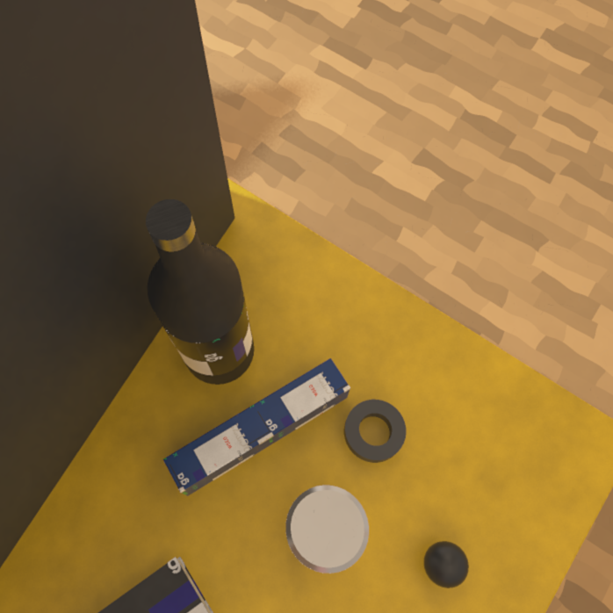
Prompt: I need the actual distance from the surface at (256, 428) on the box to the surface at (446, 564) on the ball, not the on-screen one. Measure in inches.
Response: 8.1 inches

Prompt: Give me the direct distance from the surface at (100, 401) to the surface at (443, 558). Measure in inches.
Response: 13.9 inches

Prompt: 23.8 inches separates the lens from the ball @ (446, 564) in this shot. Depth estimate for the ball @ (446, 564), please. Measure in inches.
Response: 23.8 inches

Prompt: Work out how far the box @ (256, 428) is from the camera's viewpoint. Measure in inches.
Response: 25 inches

